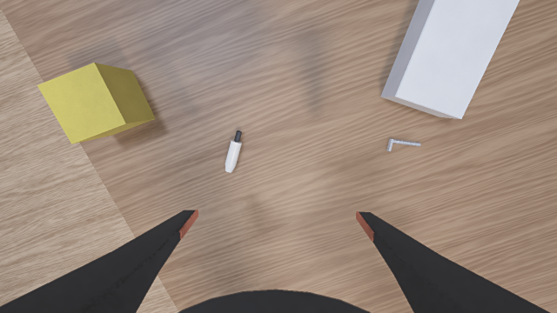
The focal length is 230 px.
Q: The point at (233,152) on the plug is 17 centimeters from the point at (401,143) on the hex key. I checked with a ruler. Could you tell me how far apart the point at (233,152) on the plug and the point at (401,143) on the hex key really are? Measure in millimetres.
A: 170 mm
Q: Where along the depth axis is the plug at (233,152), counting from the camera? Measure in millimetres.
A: Approximately 229 mm
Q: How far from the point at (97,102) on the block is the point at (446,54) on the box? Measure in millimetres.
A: Approximately 283 mm
